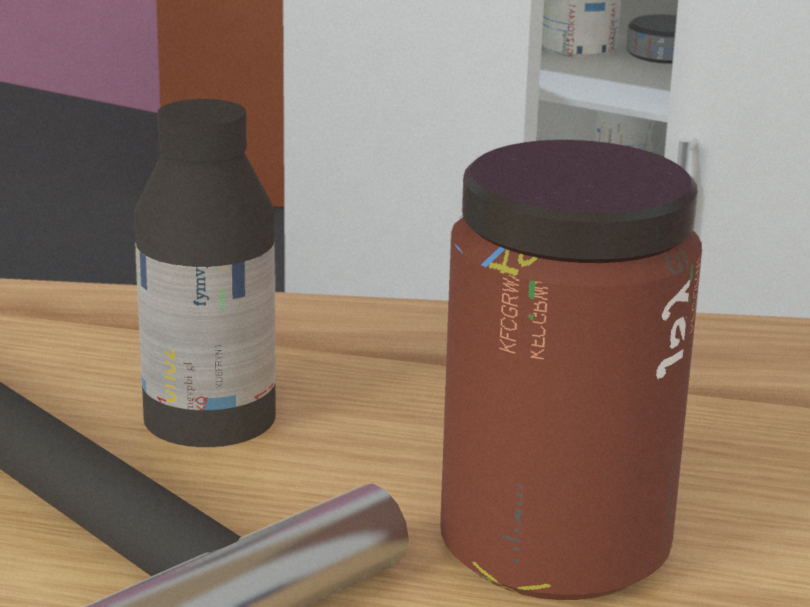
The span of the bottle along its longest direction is 4.8 inches.
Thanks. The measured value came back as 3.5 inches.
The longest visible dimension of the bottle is 3.5 inches.
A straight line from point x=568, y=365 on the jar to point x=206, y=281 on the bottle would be 4.3 inches long.
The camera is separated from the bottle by 16.4 inches.
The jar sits 13.7 inches from the camera.
